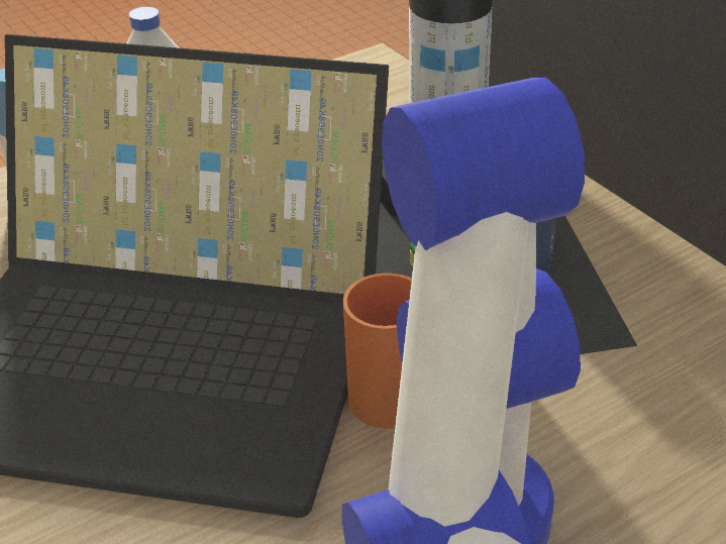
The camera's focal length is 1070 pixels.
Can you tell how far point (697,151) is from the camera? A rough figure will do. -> 49in
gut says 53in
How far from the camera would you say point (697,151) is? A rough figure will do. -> 49in
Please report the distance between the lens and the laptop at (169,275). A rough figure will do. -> 40in
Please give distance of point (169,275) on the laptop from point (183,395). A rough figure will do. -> 6in
